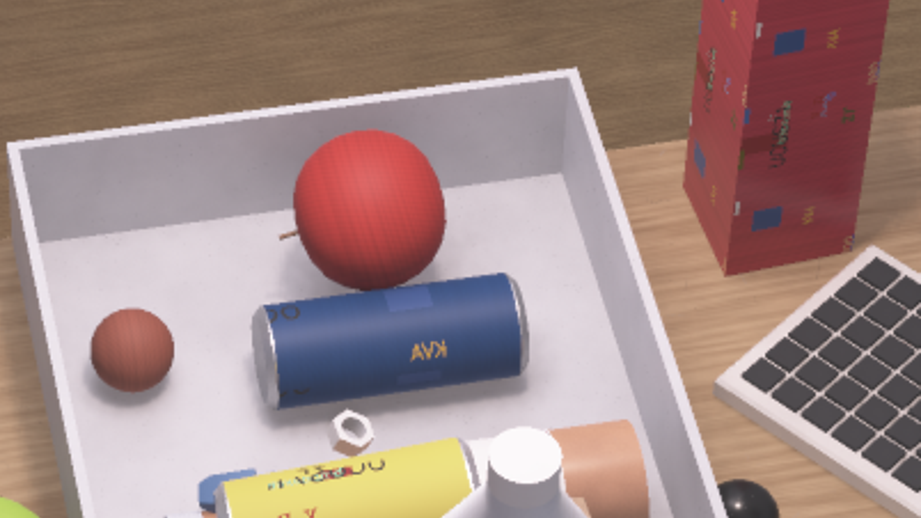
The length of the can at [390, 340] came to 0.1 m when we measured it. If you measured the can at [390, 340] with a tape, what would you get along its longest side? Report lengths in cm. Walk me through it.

Real size ≈ 10.0 cm (as stated)
There's nothing to calculate: the length is 10.0 cm.
